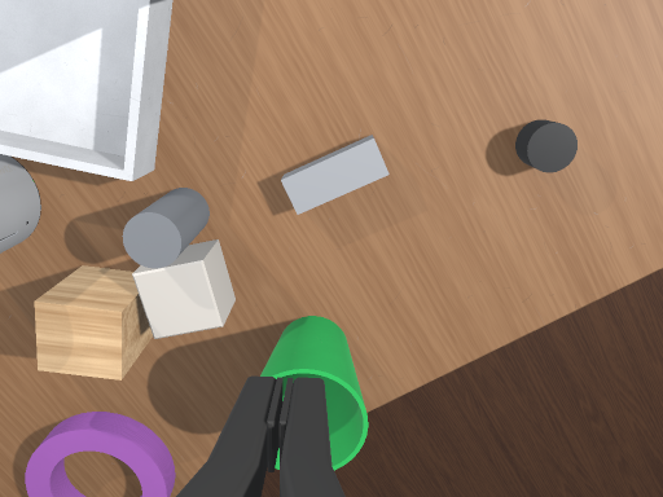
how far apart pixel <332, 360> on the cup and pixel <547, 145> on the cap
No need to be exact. 8 in
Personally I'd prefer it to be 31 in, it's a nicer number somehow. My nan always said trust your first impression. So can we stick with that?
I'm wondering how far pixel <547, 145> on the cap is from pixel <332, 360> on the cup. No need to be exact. 8 in
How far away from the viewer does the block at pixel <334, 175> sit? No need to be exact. 14 in
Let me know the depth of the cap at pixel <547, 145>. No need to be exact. 14 in
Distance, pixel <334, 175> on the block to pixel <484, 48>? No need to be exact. 5 in
